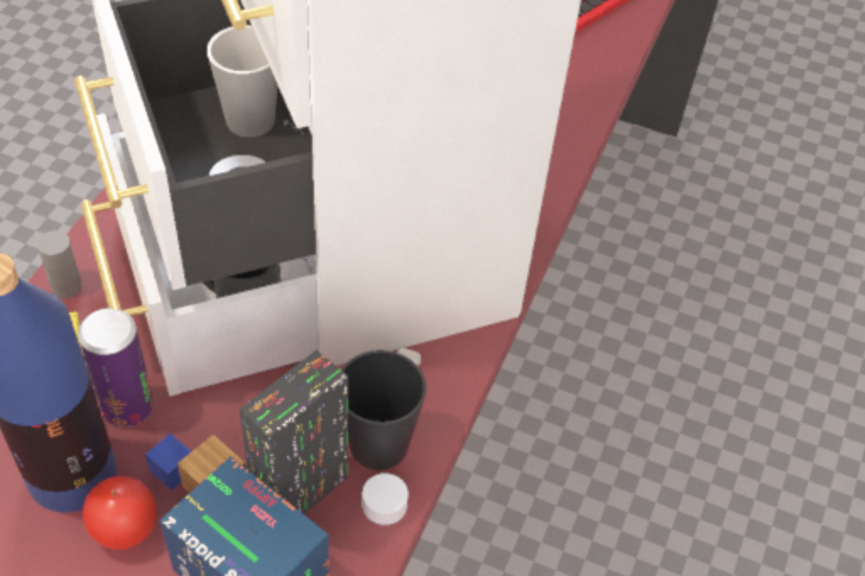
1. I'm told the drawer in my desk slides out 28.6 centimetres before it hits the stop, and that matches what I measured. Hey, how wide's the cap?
4 centimetres.
